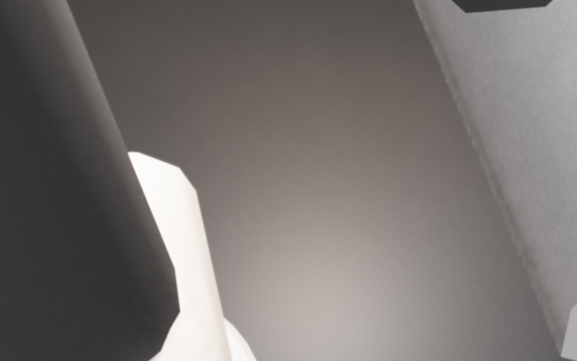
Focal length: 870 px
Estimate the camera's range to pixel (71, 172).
206 mm

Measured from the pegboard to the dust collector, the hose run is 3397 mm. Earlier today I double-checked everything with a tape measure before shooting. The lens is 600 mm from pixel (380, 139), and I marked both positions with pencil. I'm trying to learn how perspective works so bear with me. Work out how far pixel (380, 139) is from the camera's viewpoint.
600 mm

